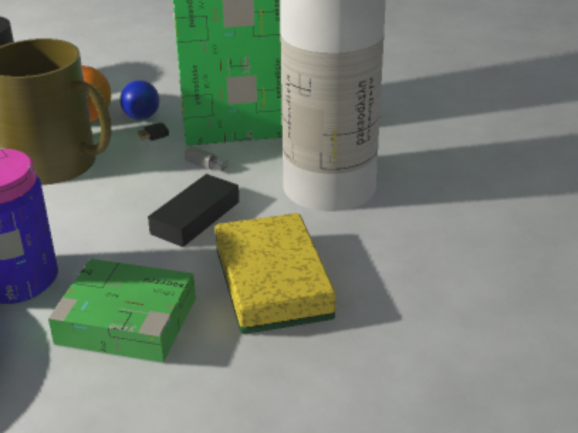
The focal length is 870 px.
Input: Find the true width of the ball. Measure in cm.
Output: About 4 centimetres across.
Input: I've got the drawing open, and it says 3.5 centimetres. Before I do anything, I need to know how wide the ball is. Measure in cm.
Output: Based on your figure, 3.5 centimetres.
